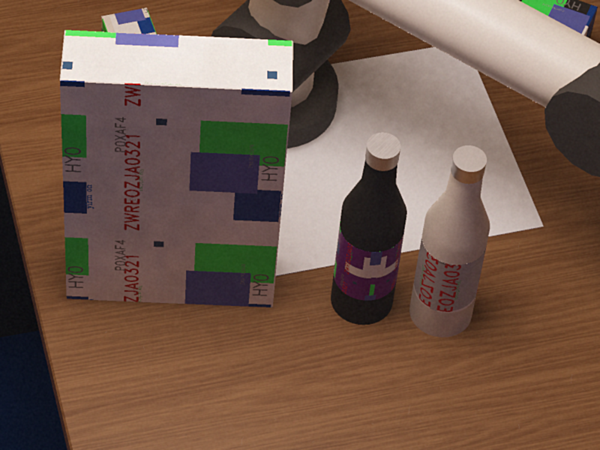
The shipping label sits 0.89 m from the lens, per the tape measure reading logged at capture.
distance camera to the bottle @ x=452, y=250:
2.06 m
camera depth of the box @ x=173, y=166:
2.01 m
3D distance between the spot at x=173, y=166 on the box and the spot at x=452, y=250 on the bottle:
0.26 m
